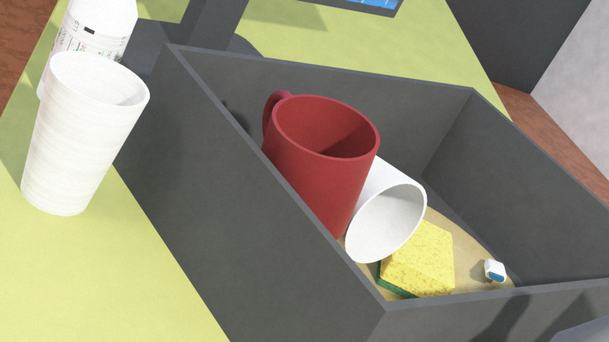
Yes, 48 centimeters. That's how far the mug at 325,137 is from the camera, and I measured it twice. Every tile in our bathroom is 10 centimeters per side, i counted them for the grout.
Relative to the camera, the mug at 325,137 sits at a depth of 48 centimeters.
